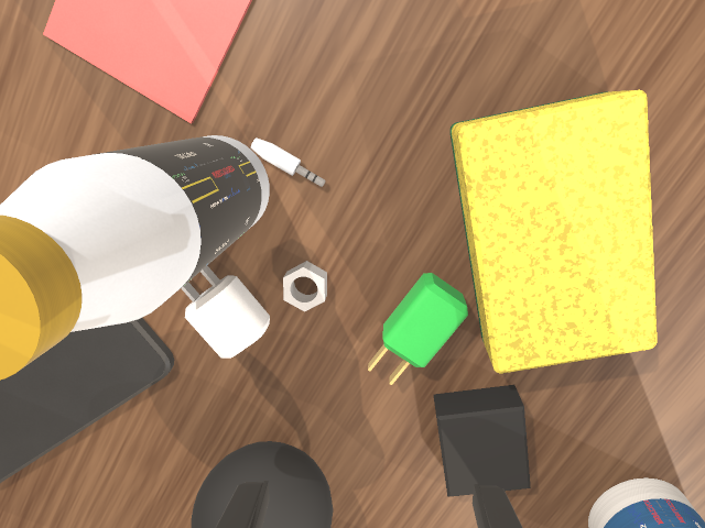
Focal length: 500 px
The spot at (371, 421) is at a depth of 26.6 centimetres.
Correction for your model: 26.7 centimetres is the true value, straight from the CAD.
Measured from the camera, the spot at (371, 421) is 26.7 centimetres away.
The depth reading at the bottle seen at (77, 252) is 10.9 centimetres.
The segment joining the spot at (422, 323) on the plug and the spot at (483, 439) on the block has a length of 6.8 centimetres.
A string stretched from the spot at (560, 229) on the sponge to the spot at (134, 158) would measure 15.2 centimetres.
